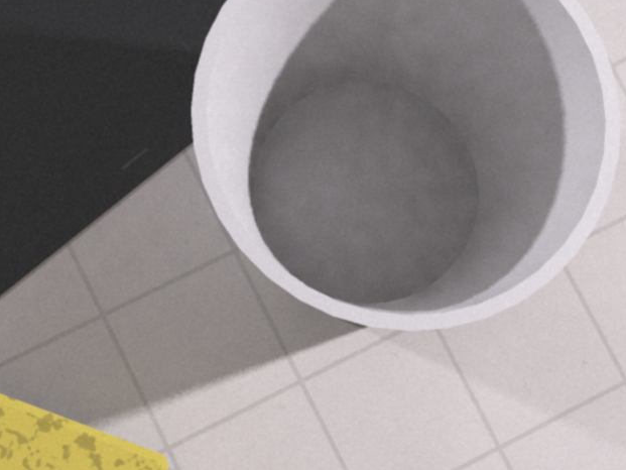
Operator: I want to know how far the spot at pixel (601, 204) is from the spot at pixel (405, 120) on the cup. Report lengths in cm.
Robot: 8.7 cm
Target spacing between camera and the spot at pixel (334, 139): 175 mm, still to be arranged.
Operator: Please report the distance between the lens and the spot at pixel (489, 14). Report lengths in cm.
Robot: 39.3 cm
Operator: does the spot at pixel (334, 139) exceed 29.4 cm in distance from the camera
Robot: yes
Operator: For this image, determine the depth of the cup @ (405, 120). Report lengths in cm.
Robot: 43.9 cm
